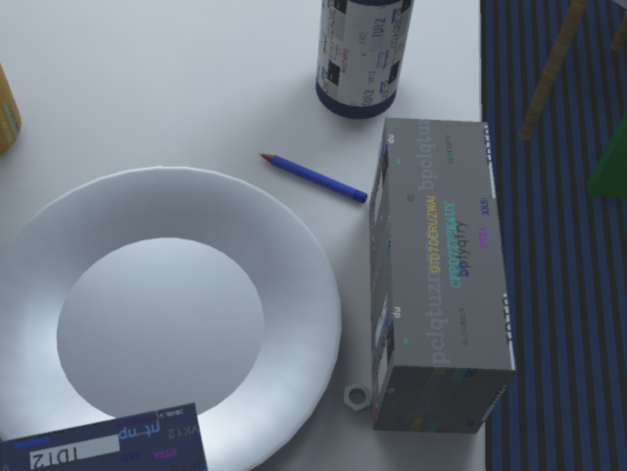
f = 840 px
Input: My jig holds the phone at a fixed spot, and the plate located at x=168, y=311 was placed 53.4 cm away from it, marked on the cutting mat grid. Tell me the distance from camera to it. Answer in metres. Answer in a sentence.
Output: It's 0.534 m away.
